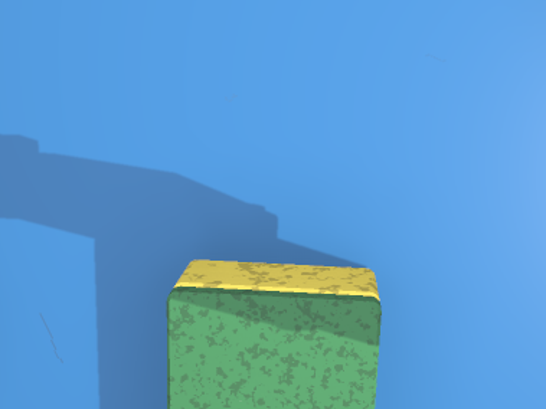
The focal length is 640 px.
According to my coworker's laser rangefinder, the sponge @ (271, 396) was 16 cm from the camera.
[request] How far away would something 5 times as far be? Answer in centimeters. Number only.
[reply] 80
